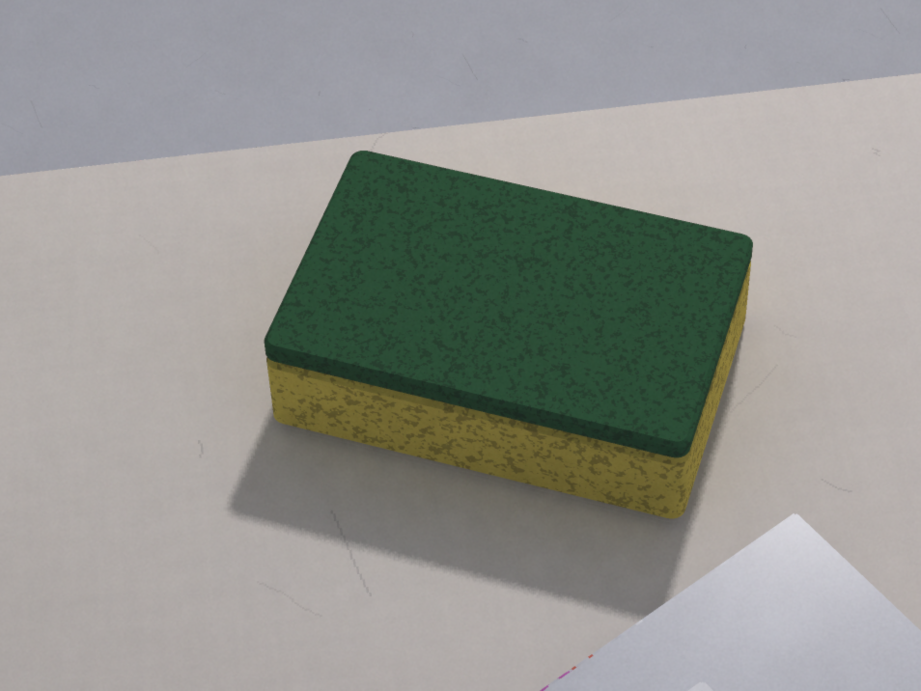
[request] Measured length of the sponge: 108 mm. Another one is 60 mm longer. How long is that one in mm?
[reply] 168 mm.
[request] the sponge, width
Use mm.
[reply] About 74 mm.
